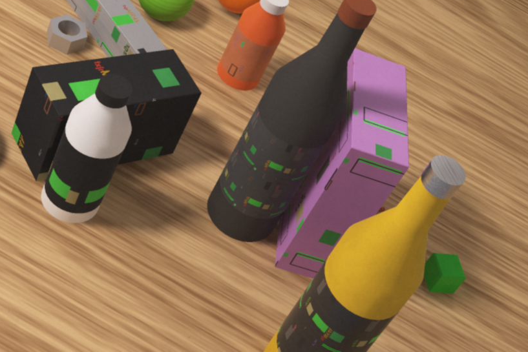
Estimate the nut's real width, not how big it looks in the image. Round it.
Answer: approx. 0.04 m
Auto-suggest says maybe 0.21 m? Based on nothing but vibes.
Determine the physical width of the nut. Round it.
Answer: approx. 0.04 m
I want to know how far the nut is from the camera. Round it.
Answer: approx. 1.13 m
